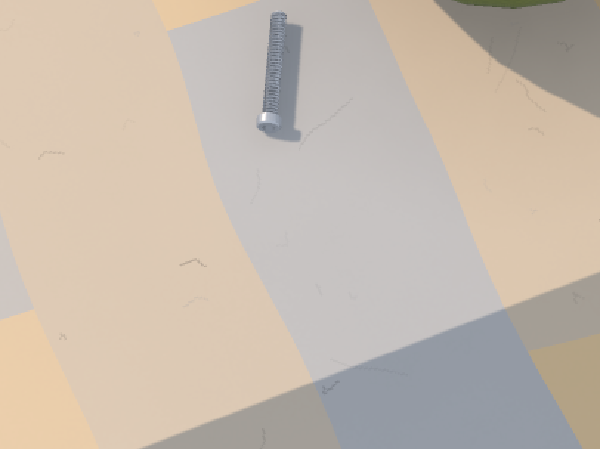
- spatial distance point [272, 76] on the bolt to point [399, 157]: 2.8 centimetres
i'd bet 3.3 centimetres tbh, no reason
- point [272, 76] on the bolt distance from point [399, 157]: 2.8 centimetres
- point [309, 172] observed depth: 40.1 centimetres
